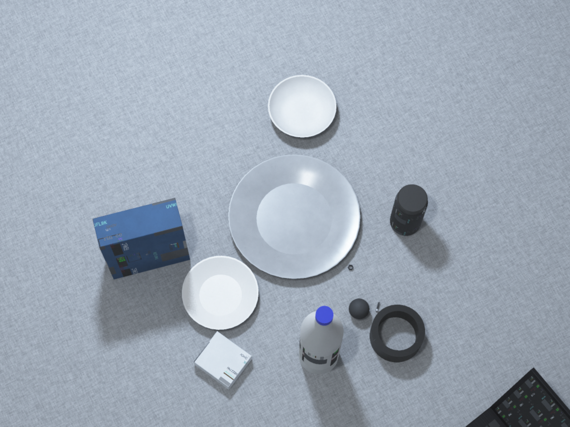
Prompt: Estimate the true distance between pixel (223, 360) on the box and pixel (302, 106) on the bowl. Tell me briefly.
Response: About 0.56 m.

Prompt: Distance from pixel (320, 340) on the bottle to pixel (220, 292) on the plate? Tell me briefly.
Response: Just about 0.32 m.

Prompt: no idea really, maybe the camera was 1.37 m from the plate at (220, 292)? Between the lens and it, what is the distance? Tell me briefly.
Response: 2.32 m from the camera.

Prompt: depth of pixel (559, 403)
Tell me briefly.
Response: About 2.06 m from the camera.

